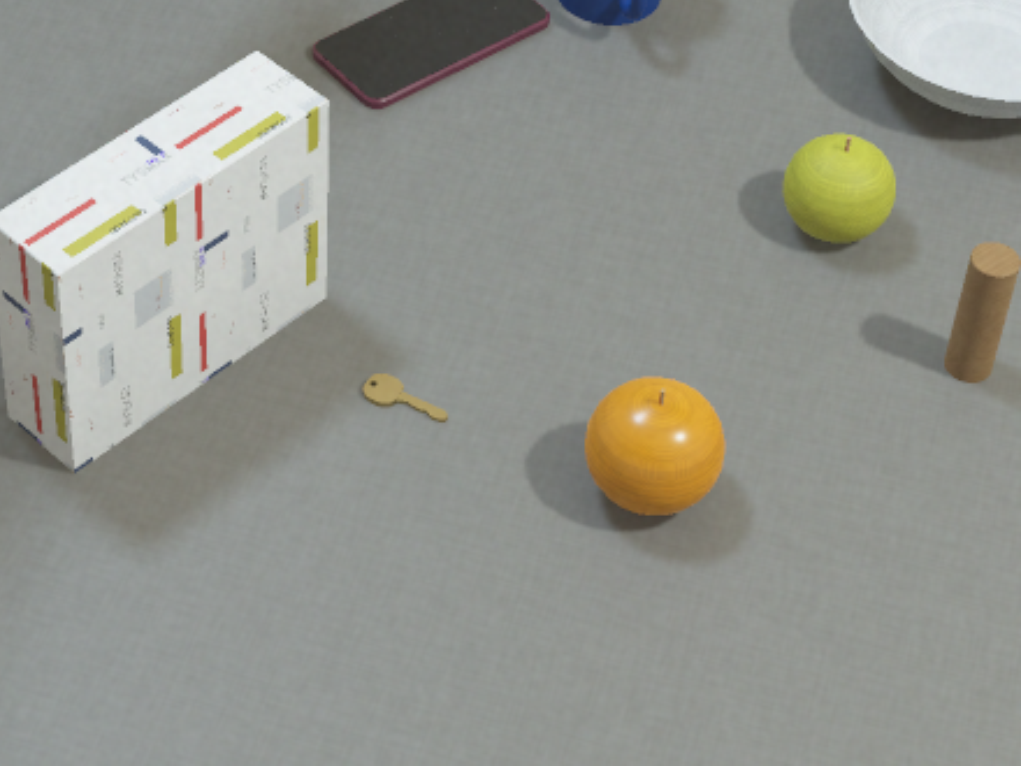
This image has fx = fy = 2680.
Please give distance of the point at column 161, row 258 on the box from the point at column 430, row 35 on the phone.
0.36 m
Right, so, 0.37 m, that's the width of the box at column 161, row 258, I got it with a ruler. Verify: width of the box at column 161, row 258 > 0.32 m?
yes
